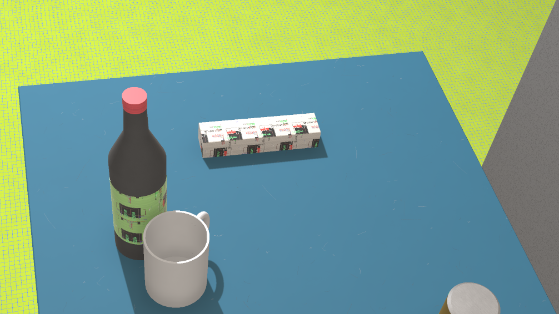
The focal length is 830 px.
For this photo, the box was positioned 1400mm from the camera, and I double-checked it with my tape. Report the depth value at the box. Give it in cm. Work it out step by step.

Distance from the camera = 140.0 cm (your figure)
So the depth is 140.0 cm.
